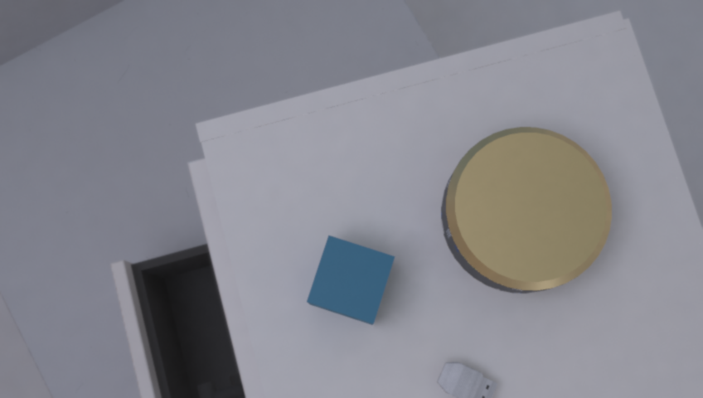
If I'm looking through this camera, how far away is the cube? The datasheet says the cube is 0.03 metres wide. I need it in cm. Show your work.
True span = 3.0 cm (as stated)
Endpoints: (317, 269), (384, 290)
Span in the image = √((384 − 317)² + (290 − 269)²) = 70 px
Focal length ≈ 830 px
Depth = focal length × true span ÷ span in the image = 830 × 3.0 ÷ 70 = 35.6 cm
